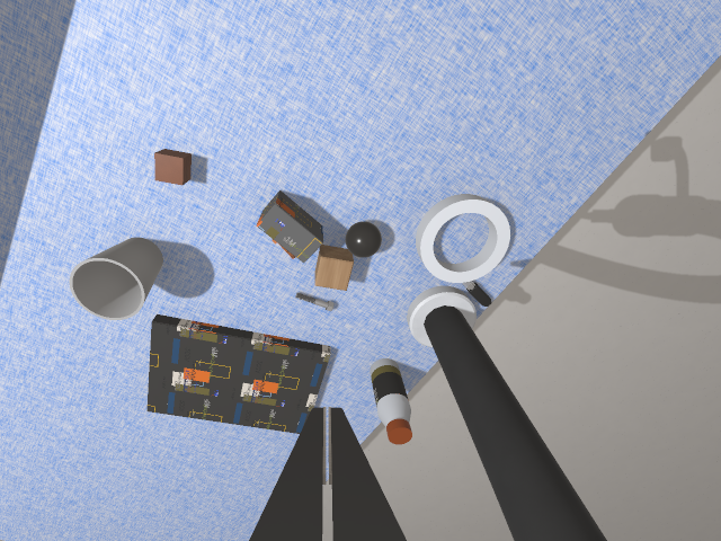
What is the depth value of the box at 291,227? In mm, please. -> 386 millimetres
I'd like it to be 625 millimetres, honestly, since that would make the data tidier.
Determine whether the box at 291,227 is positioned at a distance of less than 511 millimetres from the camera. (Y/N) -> Y
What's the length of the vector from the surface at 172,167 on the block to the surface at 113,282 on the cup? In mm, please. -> 159 millimetres
